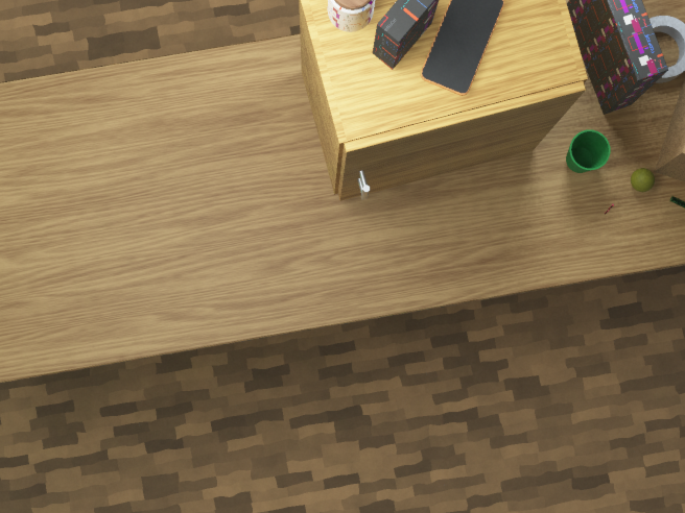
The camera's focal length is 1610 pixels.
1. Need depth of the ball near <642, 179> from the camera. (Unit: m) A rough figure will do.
Close to 2.8 metres.
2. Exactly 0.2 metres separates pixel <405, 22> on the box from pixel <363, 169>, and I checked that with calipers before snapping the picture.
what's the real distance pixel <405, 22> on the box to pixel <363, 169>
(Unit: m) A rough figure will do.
The stated value is 0.2 metres.
